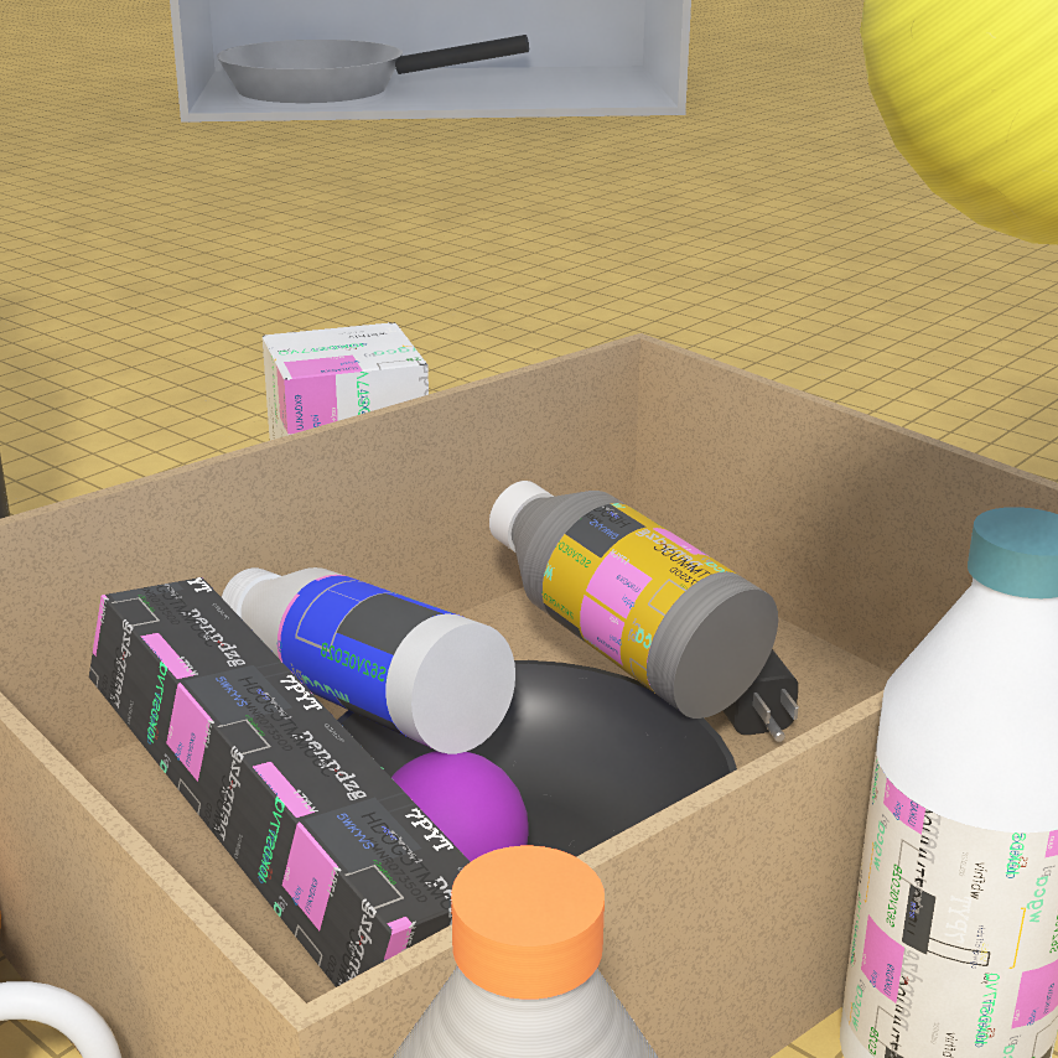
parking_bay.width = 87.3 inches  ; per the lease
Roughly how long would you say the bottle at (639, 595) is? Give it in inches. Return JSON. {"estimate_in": 5.4}
